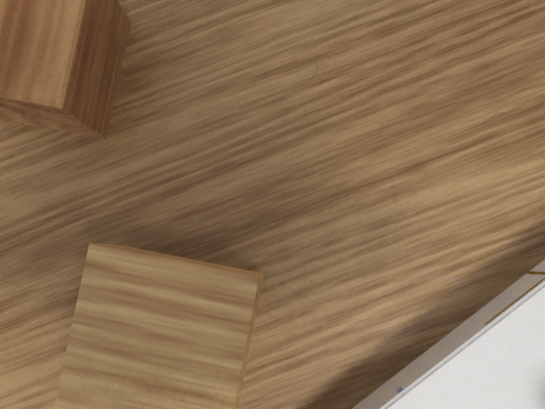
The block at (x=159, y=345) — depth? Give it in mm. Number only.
151
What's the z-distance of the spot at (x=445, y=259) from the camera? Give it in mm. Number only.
188
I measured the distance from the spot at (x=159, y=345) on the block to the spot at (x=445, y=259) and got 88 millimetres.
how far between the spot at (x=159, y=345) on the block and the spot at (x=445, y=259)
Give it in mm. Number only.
88
